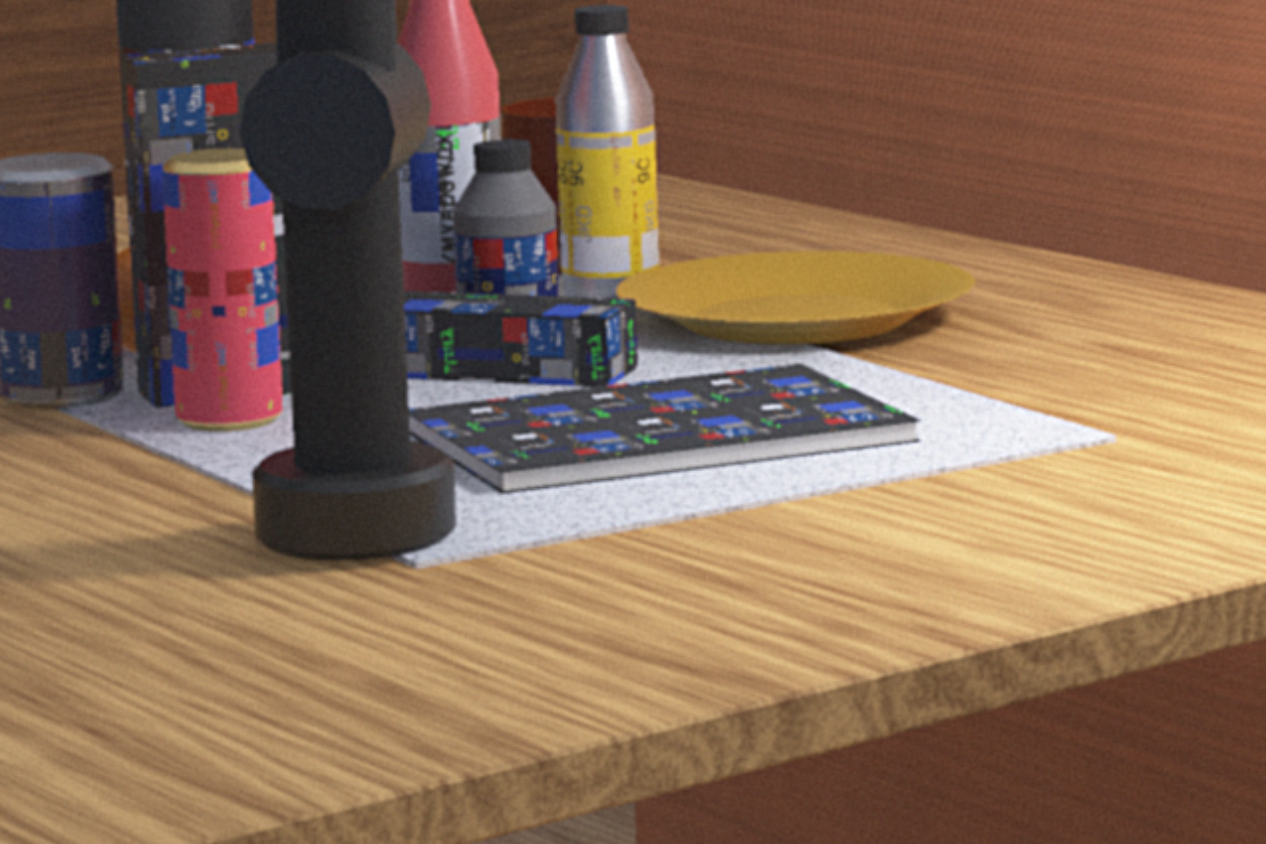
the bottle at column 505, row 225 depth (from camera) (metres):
2.23
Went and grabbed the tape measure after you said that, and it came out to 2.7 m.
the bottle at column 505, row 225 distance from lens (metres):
2.7
